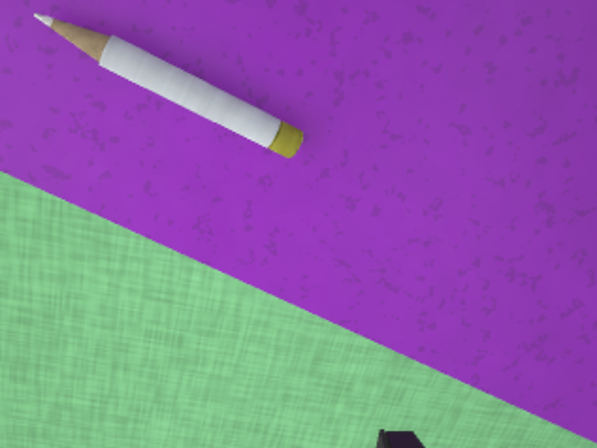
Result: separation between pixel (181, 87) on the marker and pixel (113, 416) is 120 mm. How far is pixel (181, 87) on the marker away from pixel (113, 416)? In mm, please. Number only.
120
